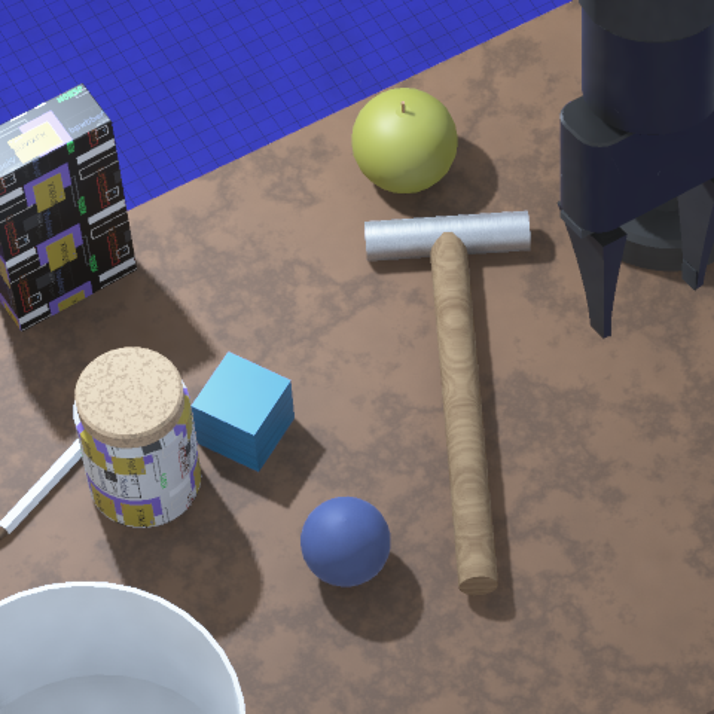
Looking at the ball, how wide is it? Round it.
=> 6 centimeters
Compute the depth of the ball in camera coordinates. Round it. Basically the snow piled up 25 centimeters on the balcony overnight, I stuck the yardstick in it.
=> 197 centimeters
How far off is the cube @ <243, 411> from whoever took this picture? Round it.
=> 203 centimeters
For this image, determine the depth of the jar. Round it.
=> 194 centimeters
